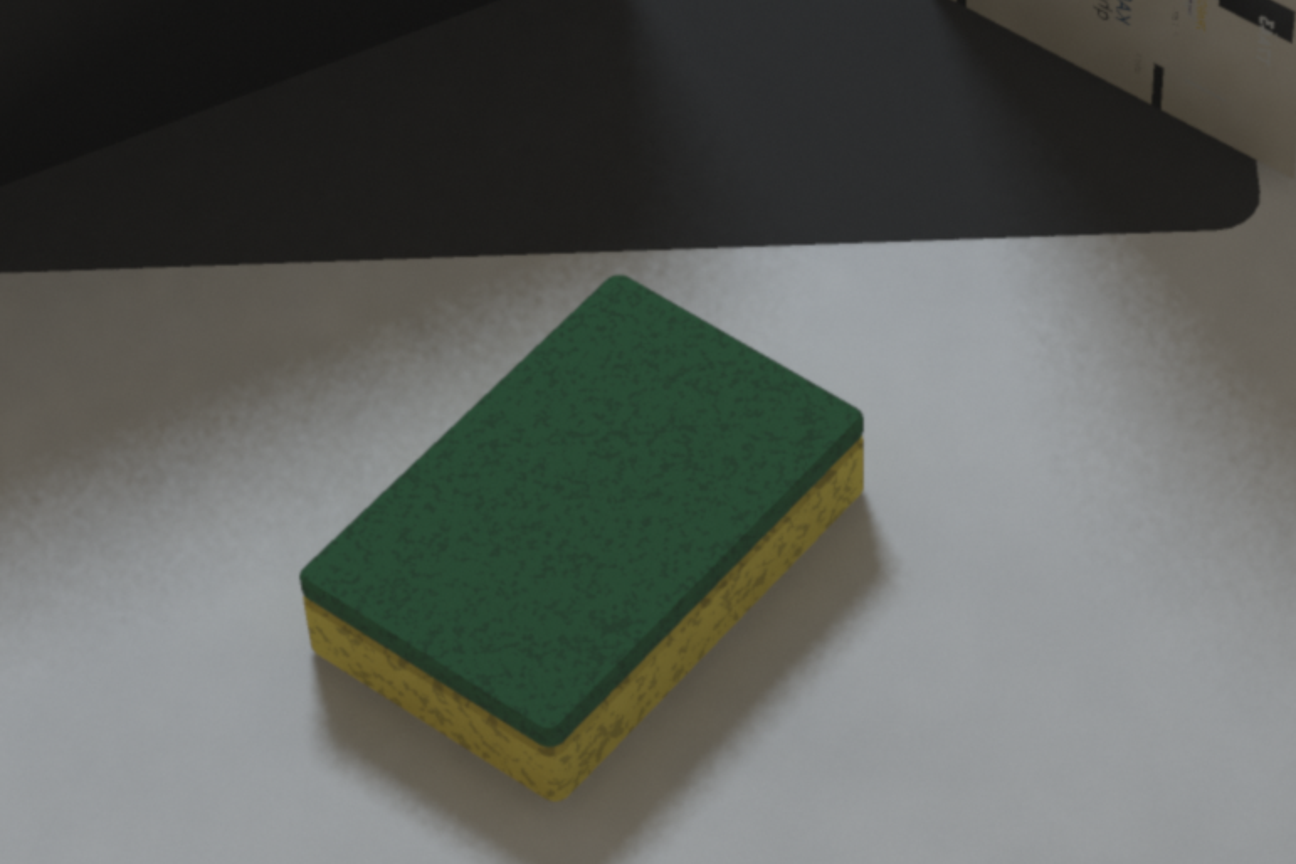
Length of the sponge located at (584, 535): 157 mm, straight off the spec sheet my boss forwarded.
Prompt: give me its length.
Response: 157 mm

